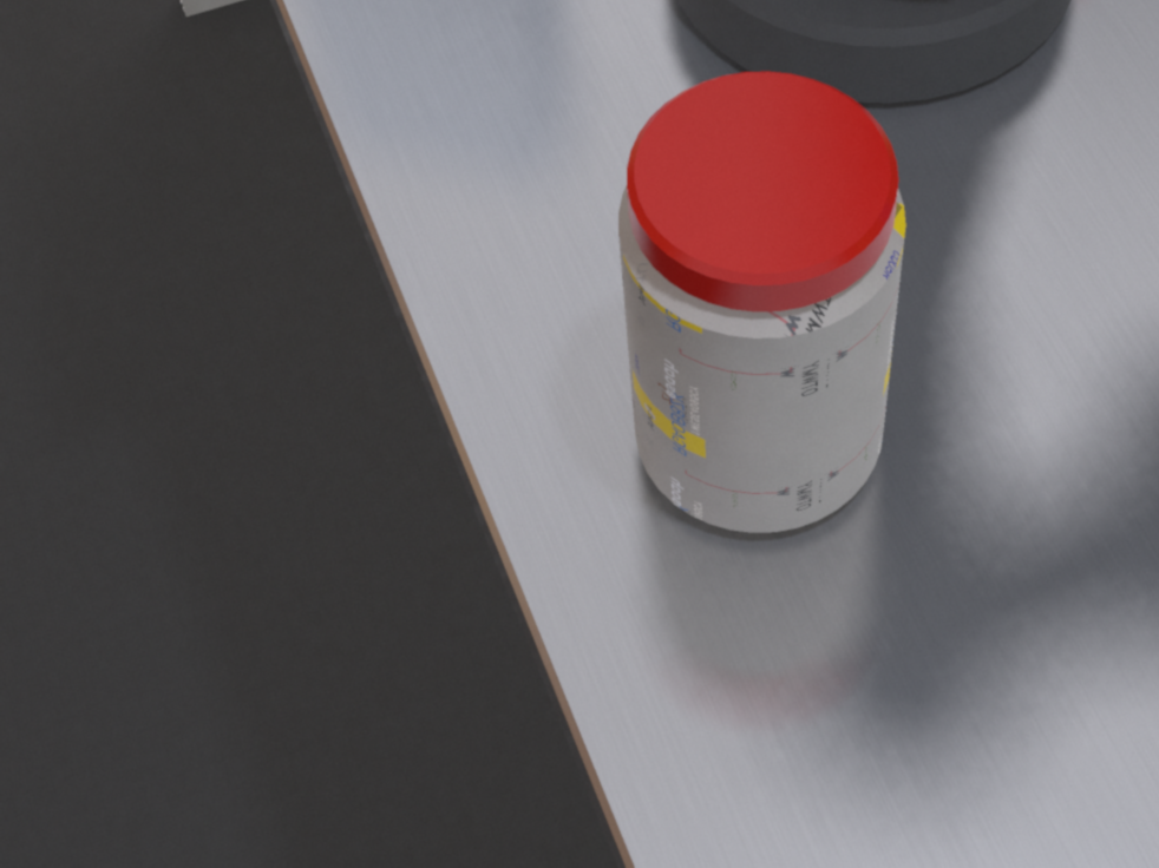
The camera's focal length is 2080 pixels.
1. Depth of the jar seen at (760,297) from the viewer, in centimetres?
49.4
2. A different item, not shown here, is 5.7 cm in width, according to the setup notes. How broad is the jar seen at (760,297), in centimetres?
6.8
